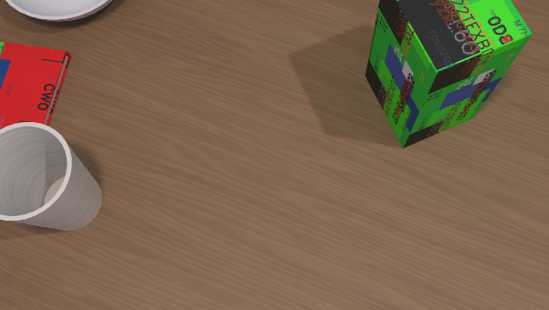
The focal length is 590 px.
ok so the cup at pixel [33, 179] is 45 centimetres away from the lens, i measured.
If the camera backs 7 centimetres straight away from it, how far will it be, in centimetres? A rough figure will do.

52

